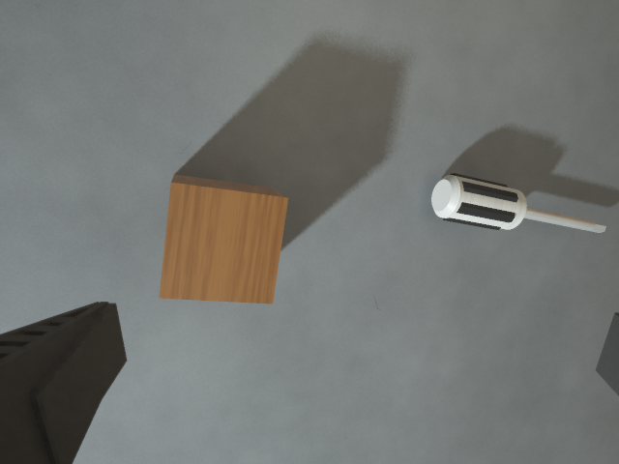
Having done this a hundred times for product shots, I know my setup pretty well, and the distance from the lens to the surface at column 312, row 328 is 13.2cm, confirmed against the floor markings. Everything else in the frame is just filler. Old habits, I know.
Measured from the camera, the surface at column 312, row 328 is 13.2cm away.
